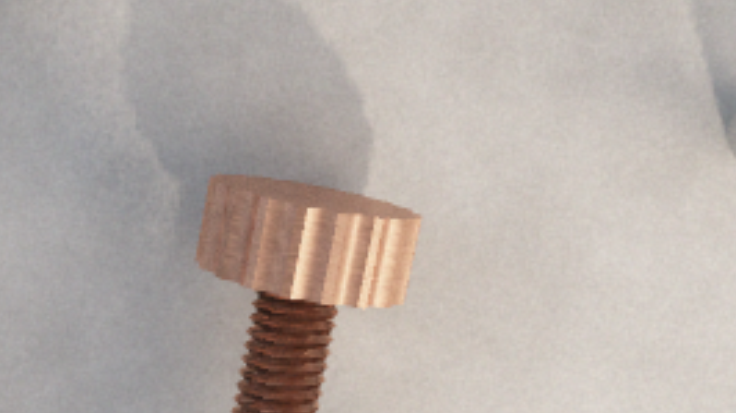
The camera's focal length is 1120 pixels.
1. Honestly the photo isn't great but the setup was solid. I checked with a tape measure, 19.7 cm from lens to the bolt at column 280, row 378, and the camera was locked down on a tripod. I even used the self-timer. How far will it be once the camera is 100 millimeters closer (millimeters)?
97 millimeters
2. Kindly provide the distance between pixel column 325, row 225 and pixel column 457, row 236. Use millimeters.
46 millimeters
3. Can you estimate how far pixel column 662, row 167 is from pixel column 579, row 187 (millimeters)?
16 millimeters
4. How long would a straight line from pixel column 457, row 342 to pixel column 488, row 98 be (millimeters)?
48 millimeters
